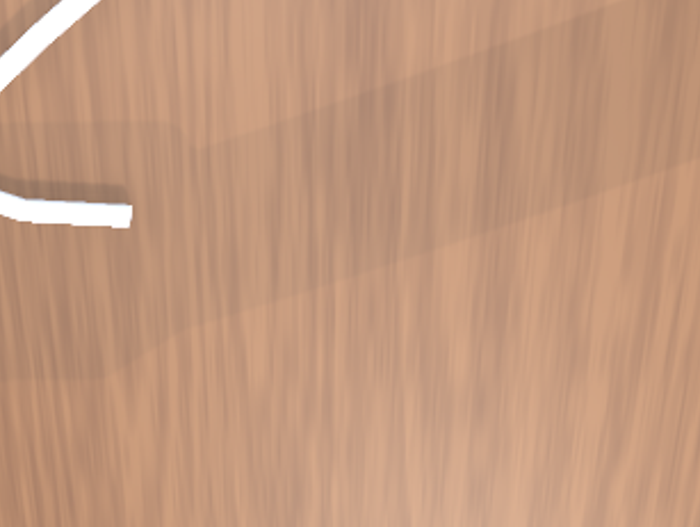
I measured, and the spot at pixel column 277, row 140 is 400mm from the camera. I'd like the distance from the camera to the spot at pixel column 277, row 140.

400mm.

